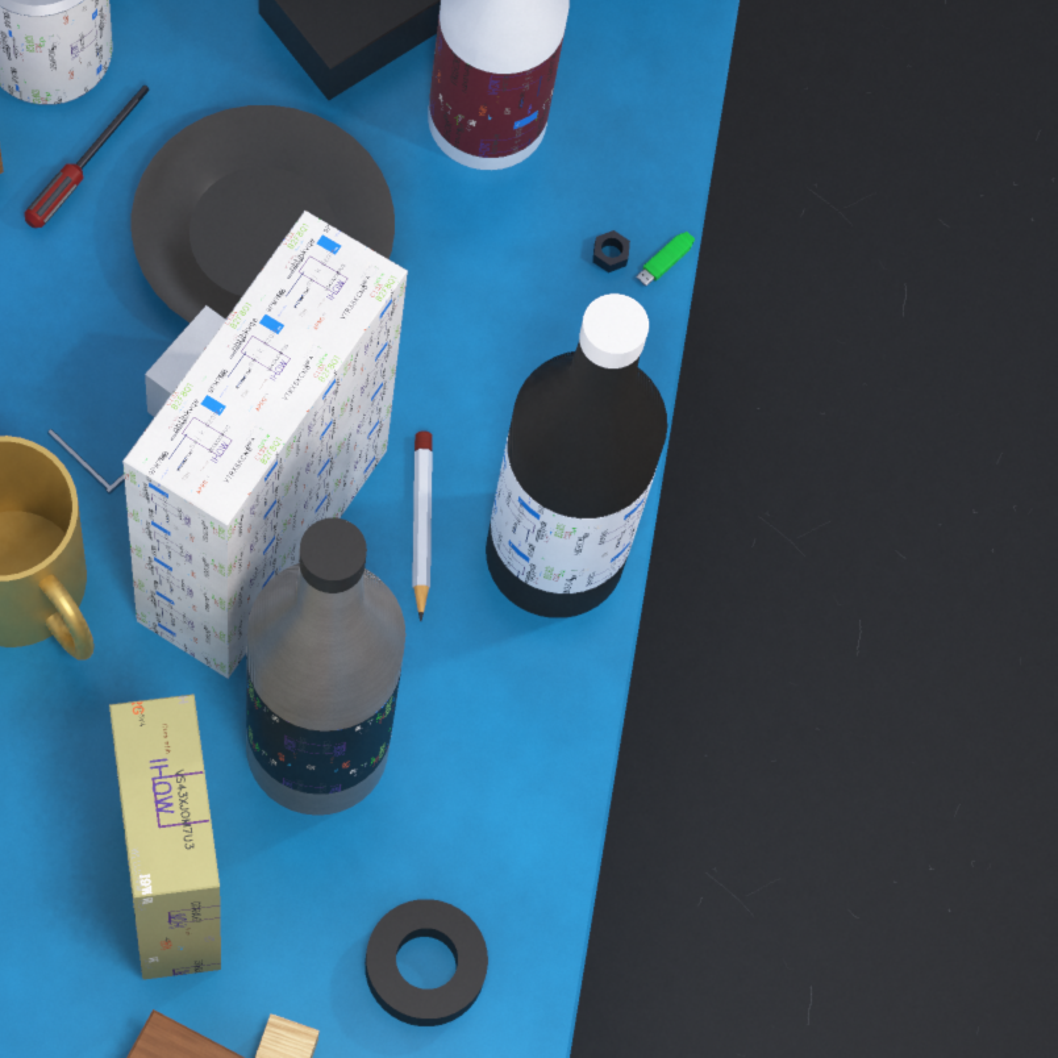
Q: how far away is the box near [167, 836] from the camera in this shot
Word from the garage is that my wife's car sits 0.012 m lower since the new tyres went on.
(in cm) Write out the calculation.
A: Actual size ≈ 4.0 cm
Edge pixels: (127, 842), (211, 831)
Size in pixels = √((211 - 127)² + (842 - 831)²) = 85 px
Focal length ≈ 3240 px
Distance = focal length × actual size / size in pixels = 3240 × 4.0 / 85 = 152.5 cm
